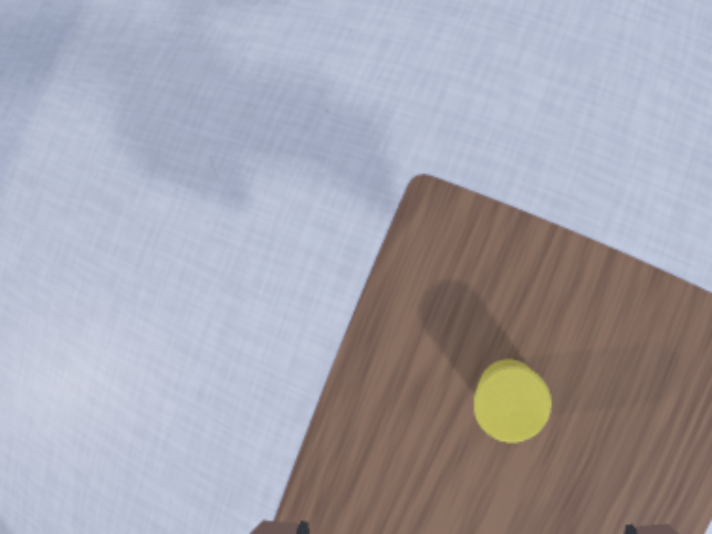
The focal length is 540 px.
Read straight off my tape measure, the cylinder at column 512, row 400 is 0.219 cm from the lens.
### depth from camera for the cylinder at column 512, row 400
I think there's been a mix-up: it looks like 0.219 meters, not 0.219 cm.

